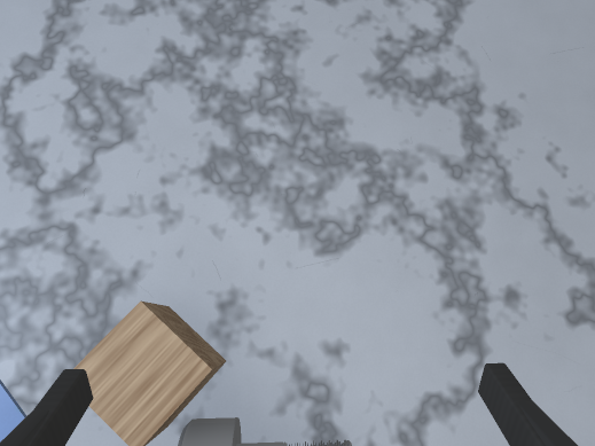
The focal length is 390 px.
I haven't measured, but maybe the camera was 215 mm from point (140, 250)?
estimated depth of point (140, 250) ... 184 mm.
